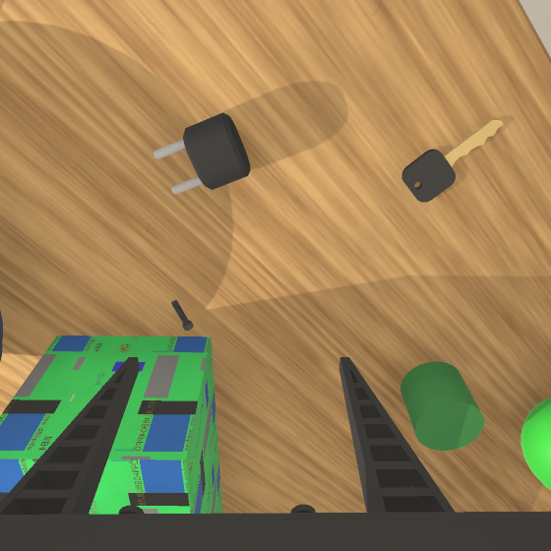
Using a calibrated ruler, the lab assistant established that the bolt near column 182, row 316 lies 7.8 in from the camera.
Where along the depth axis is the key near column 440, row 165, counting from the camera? 6.6 in.
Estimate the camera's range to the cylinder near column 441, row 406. 7.6 in.
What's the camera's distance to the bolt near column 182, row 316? 7.8 in.
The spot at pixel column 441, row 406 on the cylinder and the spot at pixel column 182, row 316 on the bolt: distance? 4.6 in.
